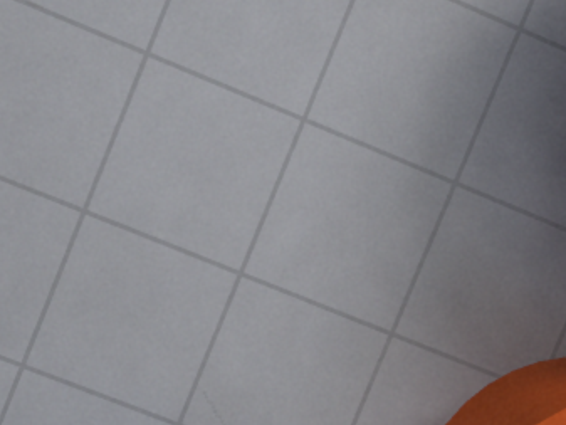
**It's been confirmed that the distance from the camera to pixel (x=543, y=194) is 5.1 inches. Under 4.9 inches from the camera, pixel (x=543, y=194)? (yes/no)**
No

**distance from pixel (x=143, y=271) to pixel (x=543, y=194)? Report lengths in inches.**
2.9 inches

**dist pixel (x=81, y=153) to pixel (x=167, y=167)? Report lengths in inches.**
0.6 inches

